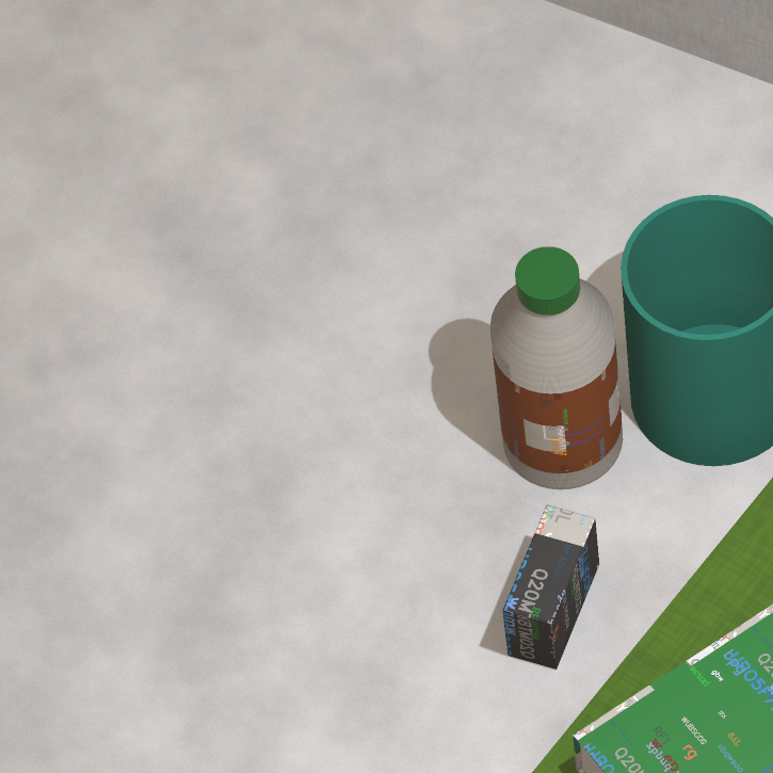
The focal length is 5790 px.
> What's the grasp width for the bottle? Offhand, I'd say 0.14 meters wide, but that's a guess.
0.06 meters
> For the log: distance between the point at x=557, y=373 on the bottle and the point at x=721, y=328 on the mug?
0.15 meters
